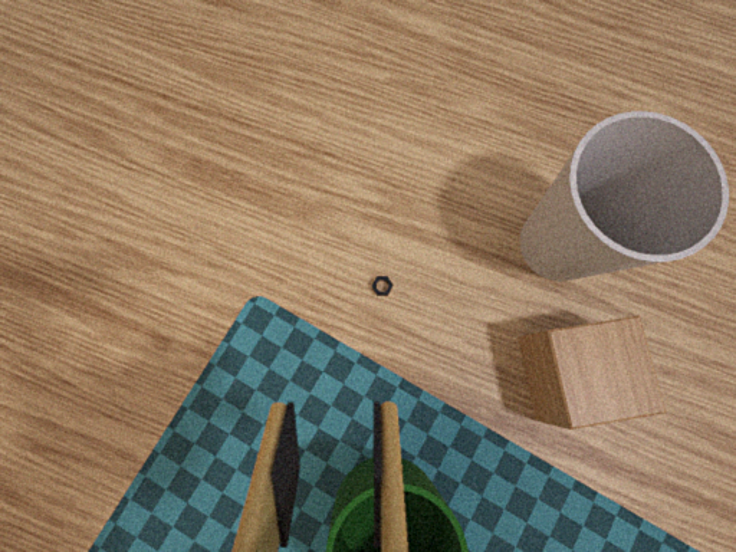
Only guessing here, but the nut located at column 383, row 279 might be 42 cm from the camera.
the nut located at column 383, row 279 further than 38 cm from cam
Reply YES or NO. NO.
